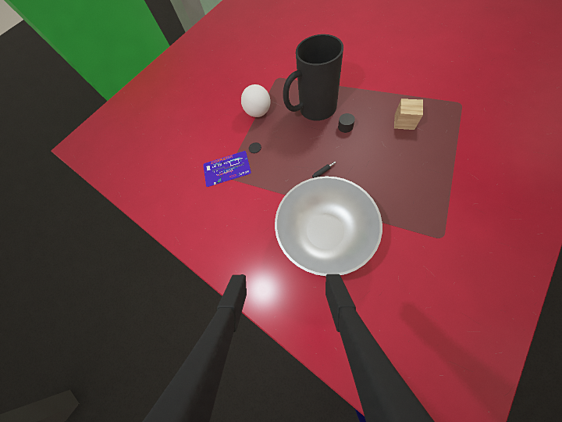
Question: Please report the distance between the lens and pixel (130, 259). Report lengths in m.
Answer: Pixel (130, 259) sits about 1.256 m away.

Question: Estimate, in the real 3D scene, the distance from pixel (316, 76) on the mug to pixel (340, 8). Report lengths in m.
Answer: I get 0.379 m.

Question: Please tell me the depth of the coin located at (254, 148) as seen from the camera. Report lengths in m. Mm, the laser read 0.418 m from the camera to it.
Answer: It's 0.418 m, as stated.

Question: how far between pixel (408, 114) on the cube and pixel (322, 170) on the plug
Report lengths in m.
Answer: Straight line: 0.166 m.

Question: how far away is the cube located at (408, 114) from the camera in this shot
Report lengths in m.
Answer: That's 0.361 m.

